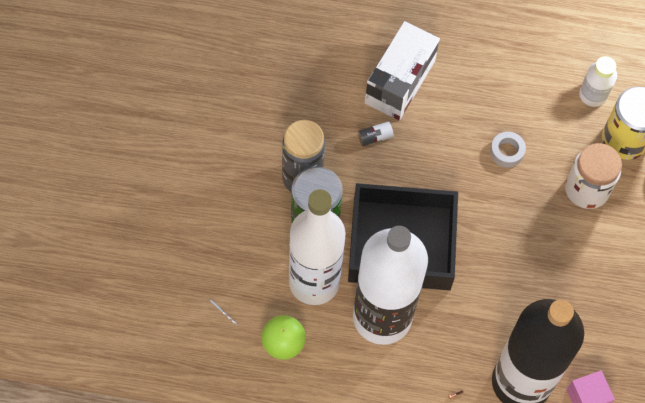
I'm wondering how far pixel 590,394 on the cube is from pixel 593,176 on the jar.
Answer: 32 cm
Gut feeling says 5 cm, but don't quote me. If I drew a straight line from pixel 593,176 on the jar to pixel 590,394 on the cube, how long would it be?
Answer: 32 cm
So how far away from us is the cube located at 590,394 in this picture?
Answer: 198 cm
